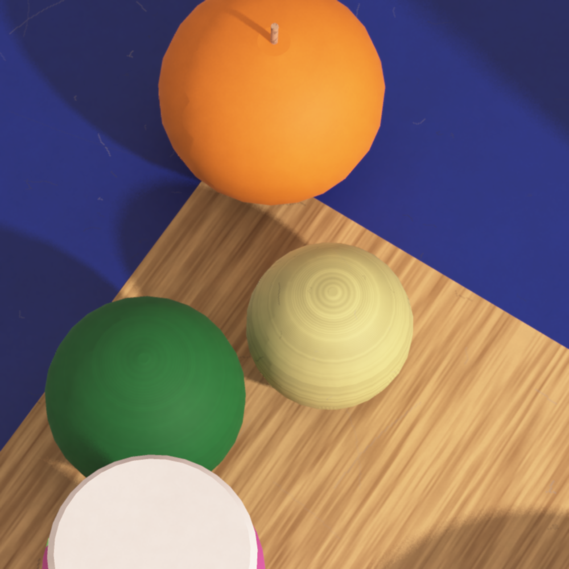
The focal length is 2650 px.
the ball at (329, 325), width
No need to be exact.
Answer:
approximately 6 cm
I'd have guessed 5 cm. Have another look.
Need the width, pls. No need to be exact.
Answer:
approximately 6 cm
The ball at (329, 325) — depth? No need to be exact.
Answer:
approximately 87 cm
